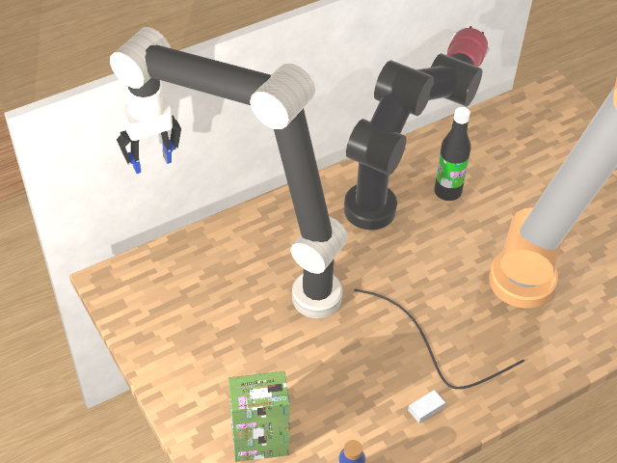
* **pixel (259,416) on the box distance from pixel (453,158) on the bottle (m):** 0.7
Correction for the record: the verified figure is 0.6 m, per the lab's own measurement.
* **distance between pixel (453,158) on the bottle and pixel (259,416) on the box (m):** 0.6
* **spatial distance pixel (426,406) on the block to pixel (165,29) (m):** 1.8
